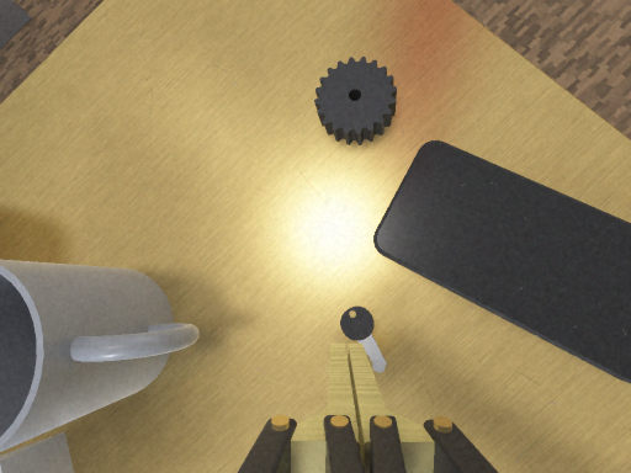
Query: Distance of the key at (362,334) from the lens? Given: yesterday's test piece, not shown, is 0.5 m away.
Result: The key at (362,334) sits about 0.205 m away.
